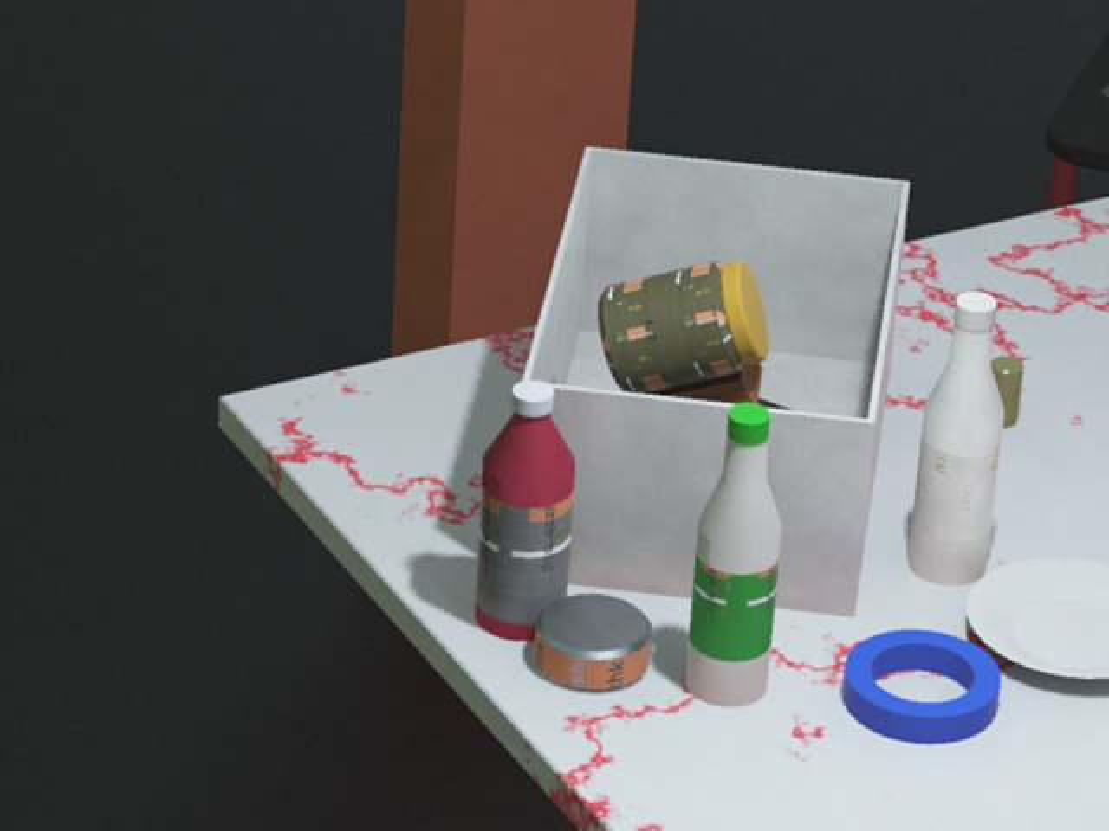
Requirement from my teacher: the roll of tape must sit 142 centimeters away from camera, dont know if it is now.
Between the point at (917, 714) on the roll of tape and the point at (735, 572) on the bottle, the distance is 17 centimeters.
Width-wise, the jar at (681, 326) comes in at 8 centimeters.
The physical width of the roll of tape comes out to 11 centimeters.
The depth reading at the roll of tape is 351 centimeters.
